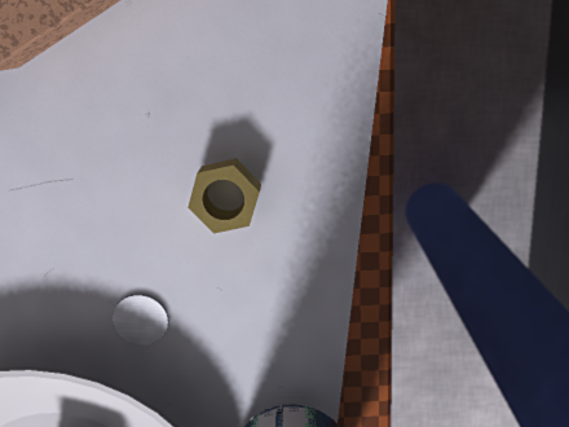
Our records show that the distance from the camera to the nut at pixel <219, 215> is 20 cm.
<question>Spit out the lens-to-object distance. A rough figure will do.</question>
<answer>20 cm</answer>
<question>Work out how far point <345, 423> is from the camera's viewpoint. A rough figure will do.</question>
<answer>23 cm</answer>
